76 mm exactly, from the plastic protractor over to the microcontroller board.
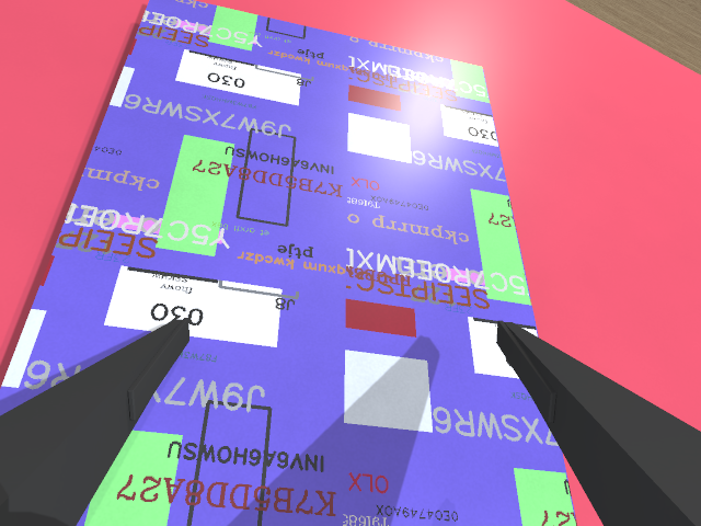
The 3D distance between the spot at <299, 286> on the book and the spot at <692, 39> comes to 2464 mm.
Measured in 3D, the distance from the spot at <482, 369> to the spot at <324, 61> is 140 mm.
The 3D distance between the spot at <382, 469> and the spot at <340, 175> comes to 100 mm.
